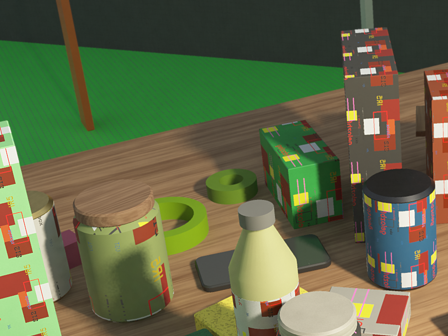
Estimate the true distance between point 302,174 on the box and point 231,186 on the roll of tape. Looks like 13.8 centimetres.
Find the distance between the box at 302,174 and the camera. Approximately 106.4 centimetres.
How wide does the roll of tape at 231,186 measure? About 6.4 centimetres.
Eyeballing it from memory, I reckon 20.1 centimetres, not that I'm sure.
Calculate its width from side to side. It's about 6.4 centimetres across.
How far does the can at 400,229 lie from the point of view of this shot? 91.6 centimetres from the camera.
